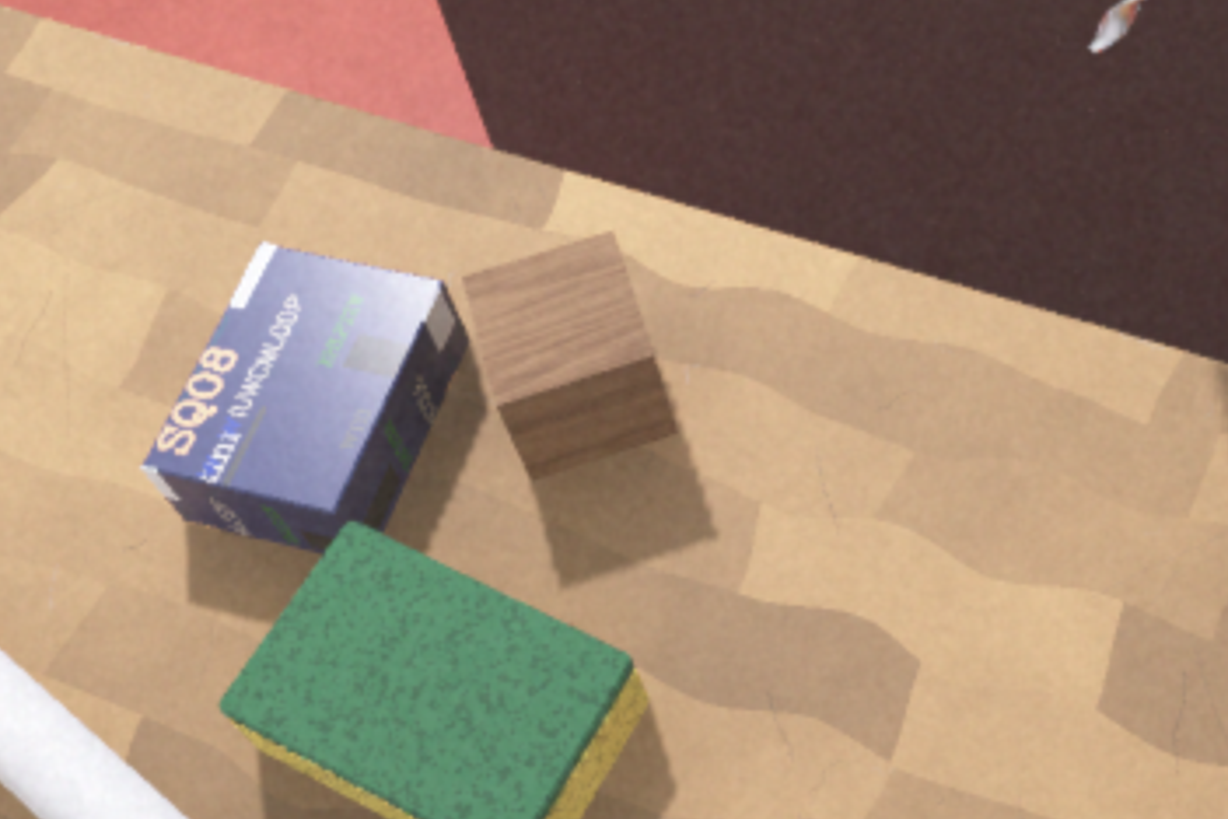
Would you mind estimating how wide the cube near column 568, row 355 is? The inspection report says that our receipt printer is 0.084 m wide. 0.047 m.
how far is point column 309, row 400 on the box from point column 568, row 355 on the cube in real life 0.081 m.
